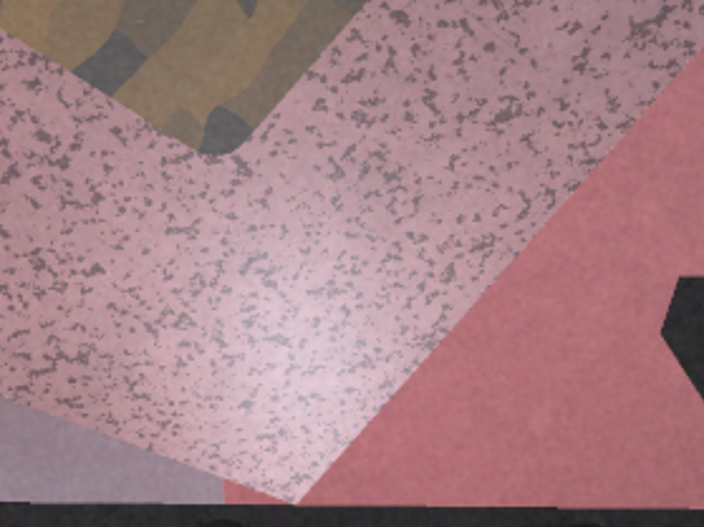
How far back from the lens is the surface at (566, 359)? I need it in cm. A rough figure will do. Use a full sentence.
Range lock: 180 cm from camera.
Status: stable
The distance between the lens and the surface at (566, 359) is 180 cm.

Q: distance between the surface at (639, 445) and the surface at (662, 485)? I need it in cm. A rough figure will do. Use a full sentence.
The segment joining the surface at (639, 445) and the surface at (662, 485) has a length of 13 cm.

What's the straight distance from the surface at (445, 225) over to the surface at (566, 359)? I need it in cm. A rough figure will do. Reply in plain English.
Straight-line distance, the surface at (445, 225) to the surface at (566, 359): 133 cm.

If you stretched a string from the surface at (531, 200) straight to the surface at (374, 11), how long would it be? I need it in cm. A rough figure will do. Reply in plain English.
Straight-line distance, the surface at (531, 200) to the surface at (374, 11): 13 cm.

